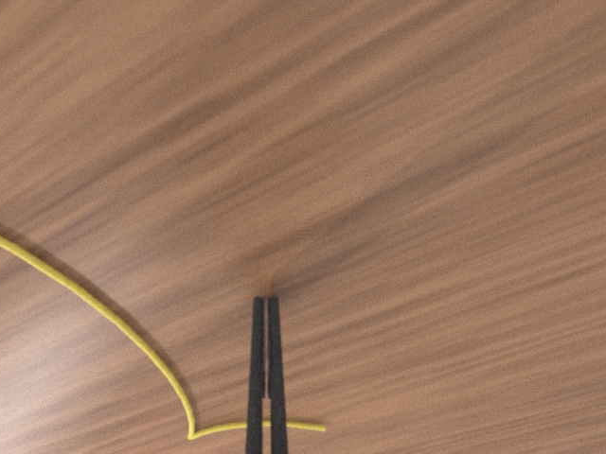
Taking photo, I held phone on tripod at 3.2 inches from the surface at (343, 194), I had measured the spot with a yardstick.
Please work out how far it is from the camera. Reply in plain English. The camera is separated from the surface at (343, 194) by 3.2 inches.
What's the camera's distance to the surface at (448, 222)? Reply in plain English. The surface at (448, 222) sits 3.6 inches from the camera.
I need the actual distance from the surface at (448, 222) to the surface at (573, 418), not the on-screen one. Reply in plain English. The direct distance between the surface at (448, 222) and the surface at (573, 418) works out to 6.1 inches.
